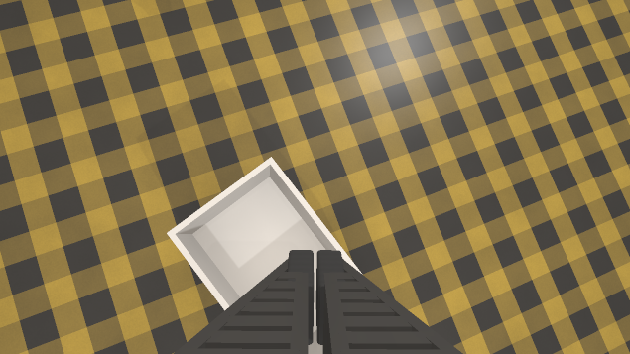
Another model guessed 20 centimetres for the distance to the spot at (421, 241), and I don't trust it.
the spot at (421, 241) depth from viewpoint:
23 centimetres
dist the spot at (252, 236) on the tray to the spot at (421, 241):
11 centimetres
